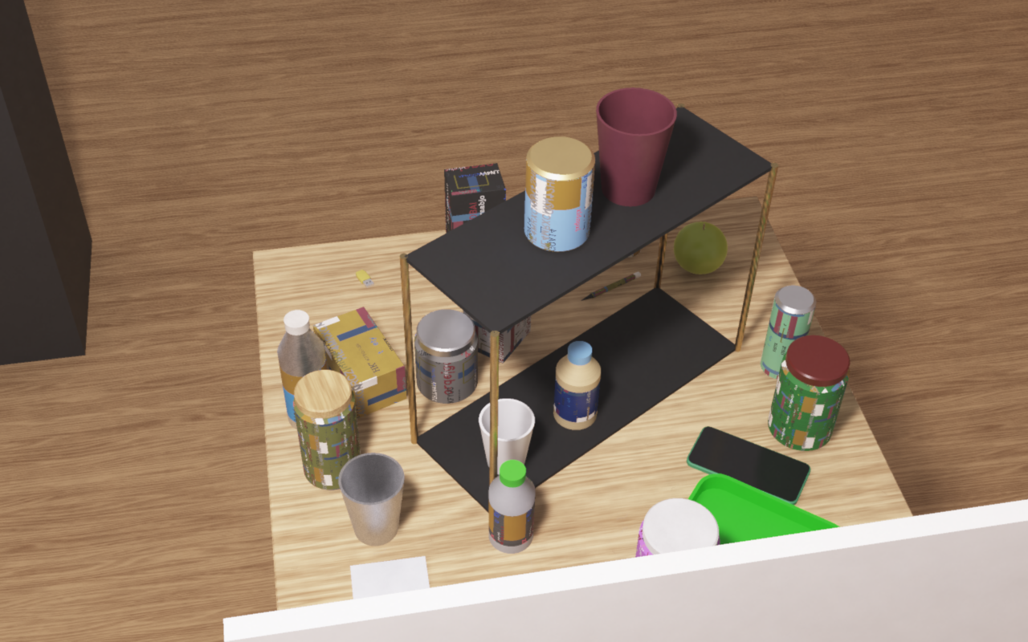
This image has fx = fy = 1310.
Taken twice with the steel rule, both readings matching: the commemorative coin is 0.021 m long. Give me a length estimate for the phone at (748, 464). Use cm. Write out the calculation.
Depth ≈ 164.8 cm
Endpoints: (693, 444), (803, 486)
Span in the image = √((803 − 693)² + (486 − 444)²) = 118 px
Actual span = depth × span in the image / focal length = 164.8 × 118 / 1310 = 14.8 cm
